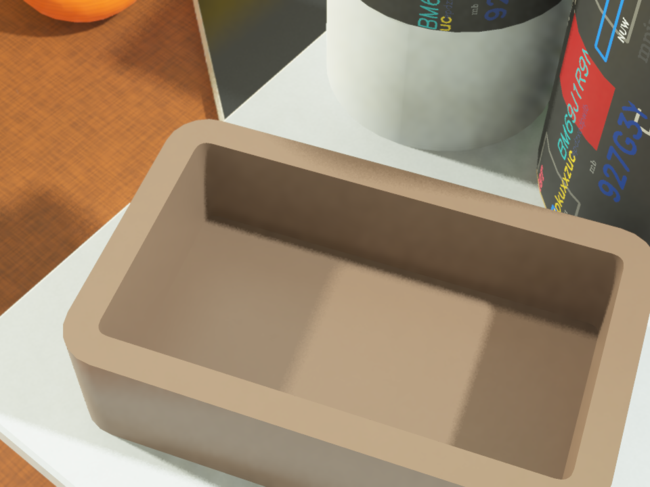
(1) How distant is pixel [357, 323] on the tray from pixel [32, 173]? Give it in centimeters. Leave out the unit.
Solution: 30.1
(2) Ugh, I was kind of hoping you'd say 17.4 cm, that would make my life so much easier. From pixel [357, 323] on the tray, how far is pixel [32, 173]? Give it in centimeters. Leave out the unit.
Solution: 30.1
